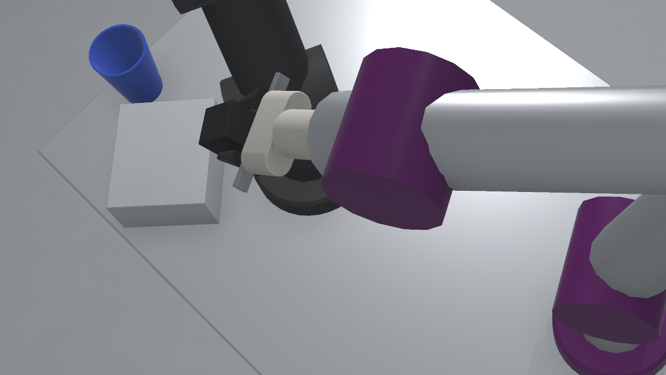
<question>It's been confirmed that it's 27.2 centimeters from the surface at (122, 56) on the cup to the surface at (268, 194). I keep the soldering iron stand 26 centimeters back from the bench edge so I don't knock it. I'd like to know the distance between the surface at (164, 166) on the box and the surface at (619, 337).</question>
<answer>55.1 centimeters</answer>
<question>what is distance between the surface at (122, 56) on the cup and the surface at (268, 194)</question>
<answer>27.2 centimeters</answer>
